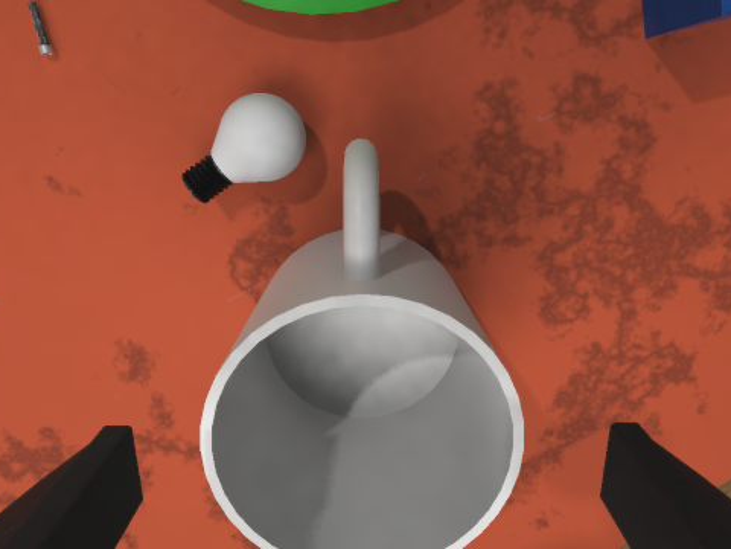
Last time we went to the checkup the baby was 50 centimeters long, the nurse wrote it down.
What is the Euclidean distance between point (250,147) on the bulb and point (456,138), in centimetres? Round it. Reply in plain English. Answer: The segment joining point (250,147) on the bulb and point (456,138) has a length of 8 centimeters.
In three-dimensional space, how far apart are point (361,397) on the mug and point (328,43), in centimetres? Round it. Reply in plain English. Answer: As the crow flies, point (361,397) on the mug to point (328,43) is 15 centimeters.
